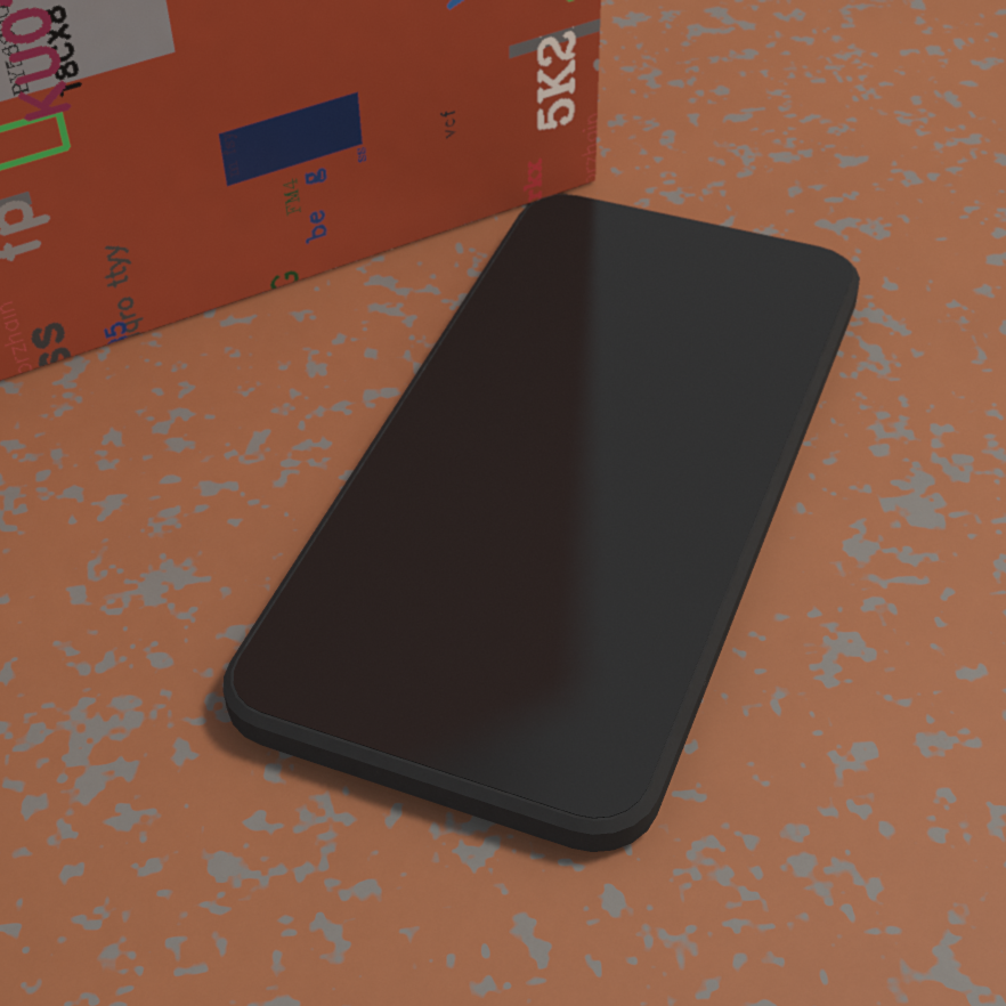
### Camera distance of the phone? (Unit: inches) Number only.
11.8

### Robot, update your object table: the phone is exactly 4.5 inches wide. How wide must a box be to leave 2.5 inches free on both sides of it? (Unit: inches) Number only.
9.5

